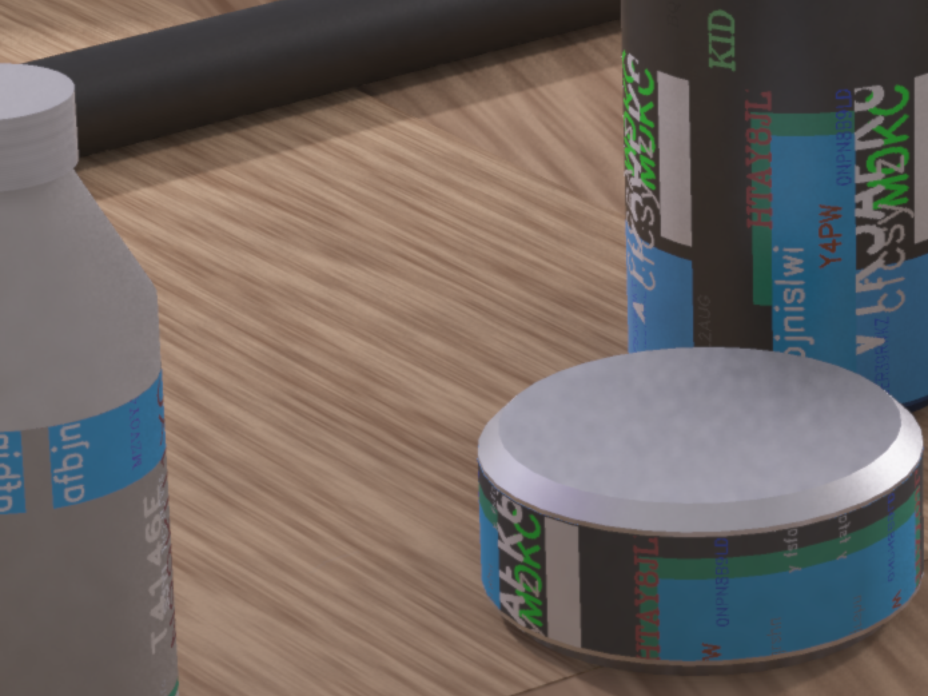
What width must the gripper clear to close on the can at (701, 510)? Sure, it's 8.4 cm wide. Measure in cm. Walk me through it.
Actual size = 8.4 cm (given)
There's nothing to calculate: the width is 8.4 cm.
